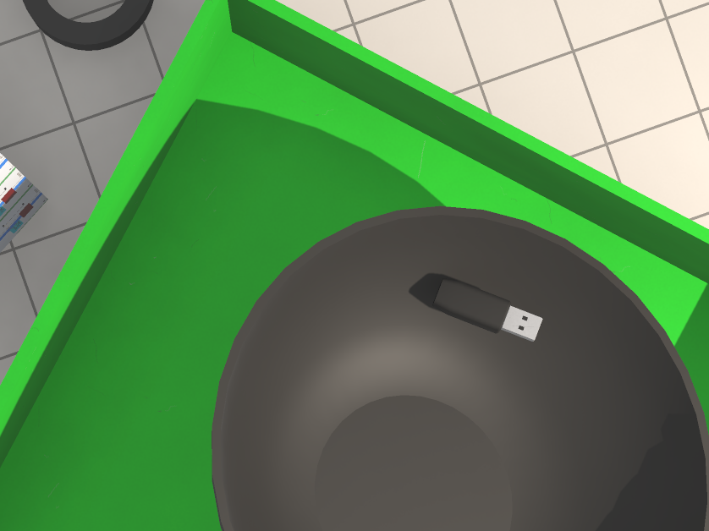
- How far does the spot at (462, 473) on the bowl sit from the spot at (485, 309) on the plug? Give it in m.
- ~0.059 meters
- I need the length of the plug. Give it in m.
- ~0.036 meters
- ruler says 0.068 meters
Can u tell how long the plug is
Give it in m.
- 0.068 meters
